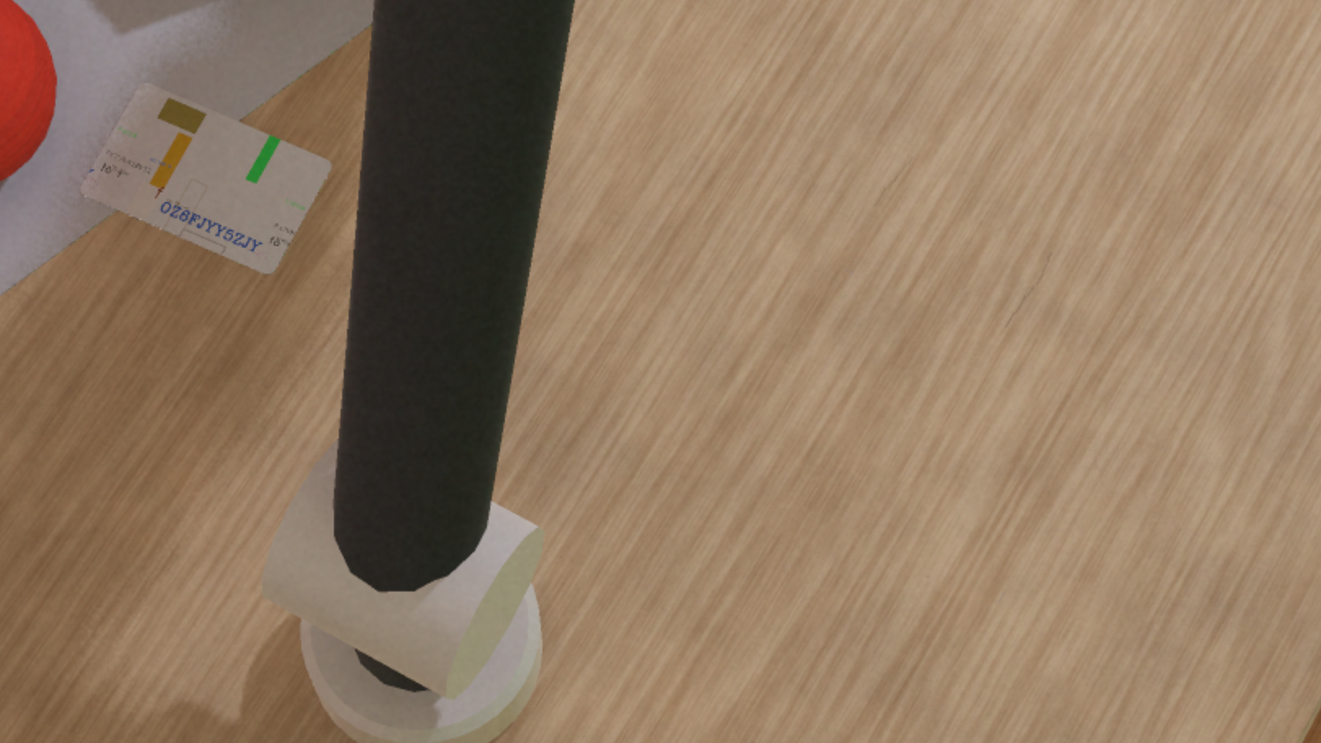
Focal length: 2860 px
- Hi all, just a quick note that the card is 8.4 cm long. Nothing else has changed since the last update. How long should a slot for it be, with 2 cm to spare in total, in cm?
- 10.4 cm
